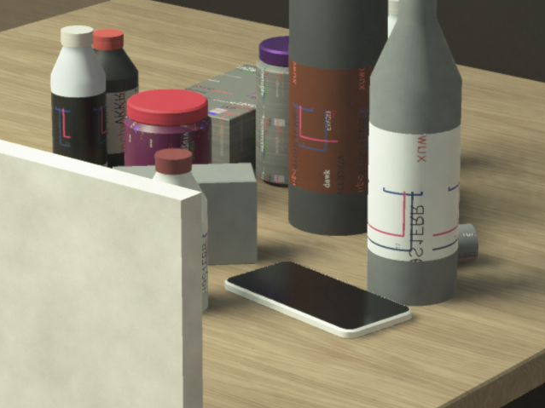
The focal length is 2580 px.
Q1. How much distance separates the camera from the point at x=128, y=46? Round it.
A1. 2.9 meters

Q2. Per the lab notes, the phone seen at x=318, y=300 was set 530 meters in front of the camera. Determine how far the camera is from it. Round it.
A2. It looks closer to 2.1 meters, so I'd double-check that 530 meters.

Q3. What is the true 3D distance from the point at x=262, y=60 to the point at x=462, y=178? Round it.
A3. 0.2 meters

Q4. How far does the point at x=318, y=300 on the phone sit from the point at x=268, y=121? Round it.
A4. 0.3 meters

